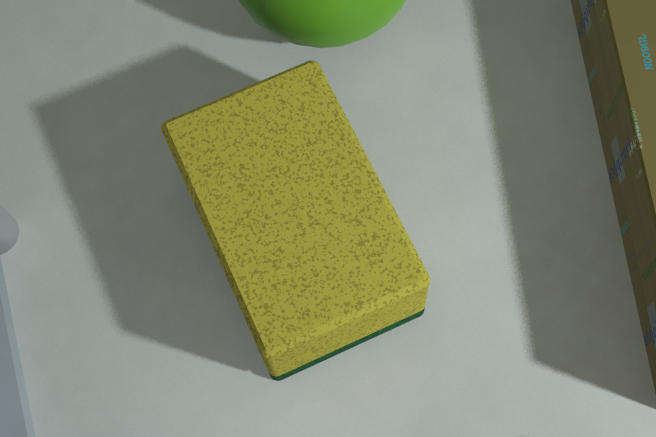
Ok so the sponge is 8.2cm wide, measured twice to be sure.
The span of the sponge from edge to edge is 8.2cm.
